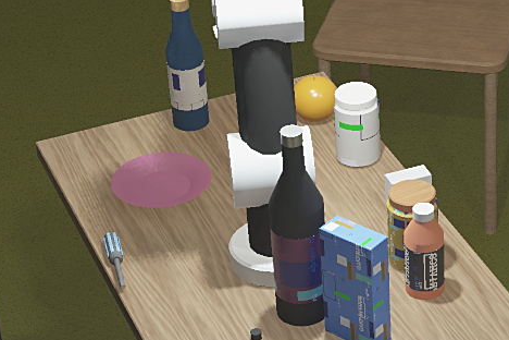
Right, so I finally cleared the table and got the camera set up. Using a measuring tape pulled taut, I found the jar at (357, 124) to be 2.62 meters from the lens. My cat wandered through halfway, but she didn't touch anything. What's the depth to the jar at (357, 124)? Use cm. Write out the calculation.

Depth ~ 262.0 cm (from the question)
So the depth is 262.0 cm.
